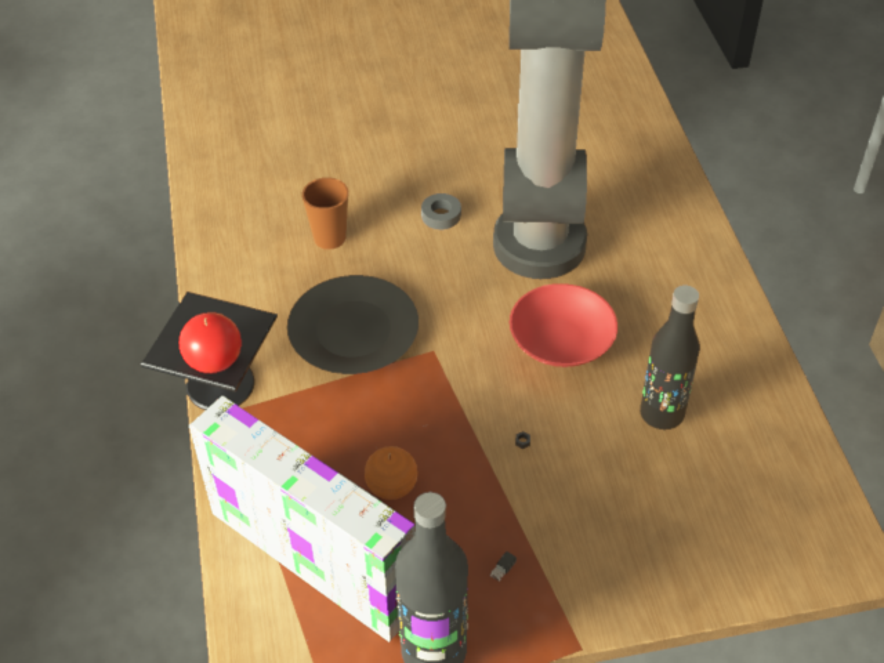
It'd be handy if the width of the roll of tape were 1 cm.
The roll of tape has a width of 6 cm.
